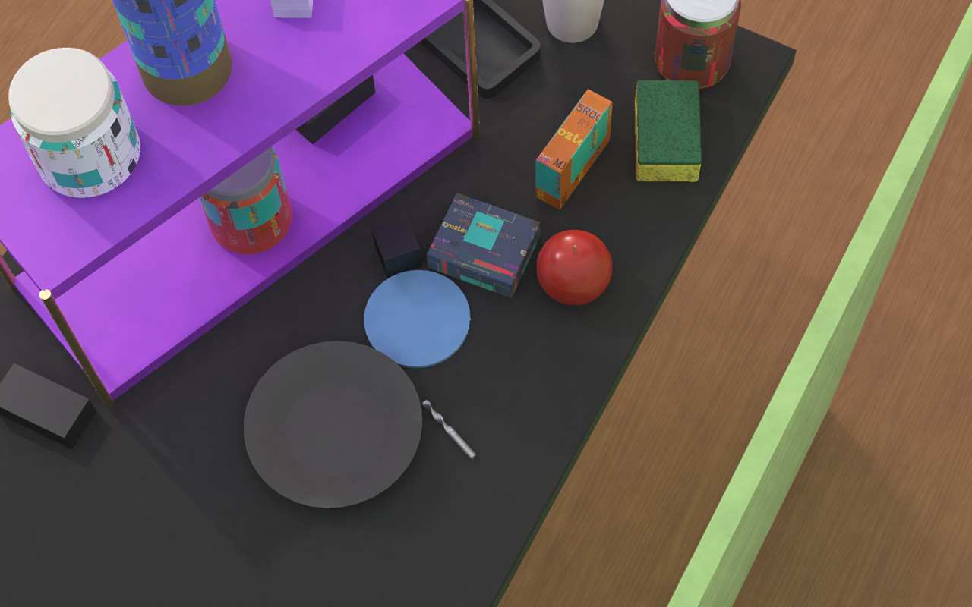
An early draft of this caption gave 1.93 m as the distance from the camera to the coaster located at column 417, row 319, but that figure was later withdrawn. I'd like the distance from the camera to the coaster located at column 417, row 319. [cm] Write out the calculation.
Real size ≈ 9.6 cm
Edges: (376, 290), (460, 346)
Size in pixels = √((460 − 376)² + (346 − 290)²) = 101 px
Focal length ≈ 1720 px
Distance from the camera = focal length × real size ÷ size in pixels = 1720 × 9.6 ÷ 101 = 163.5 cm
